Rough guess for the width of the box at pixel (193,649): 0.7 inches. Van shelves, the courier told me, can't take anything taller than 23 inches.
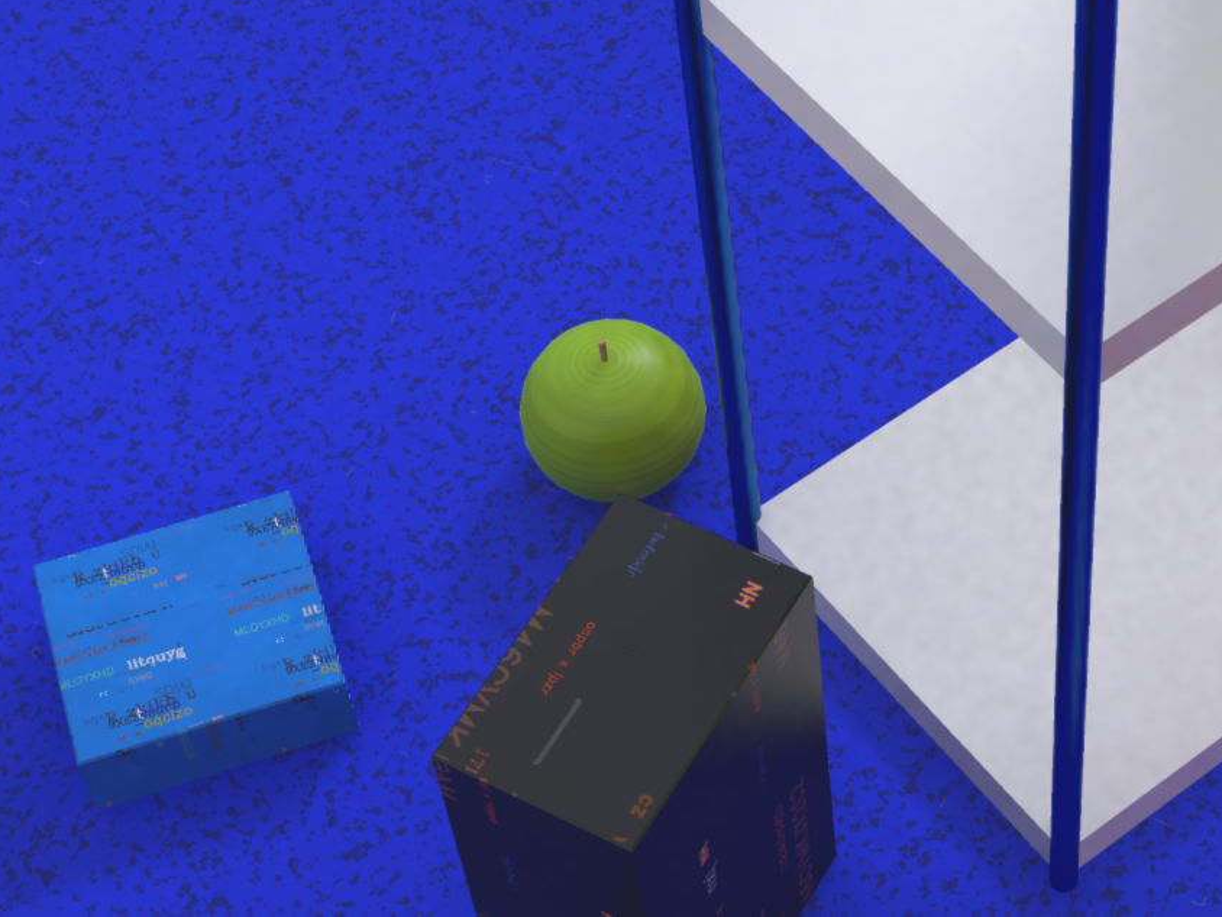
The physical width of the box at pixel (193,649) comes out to 3.4 inches.
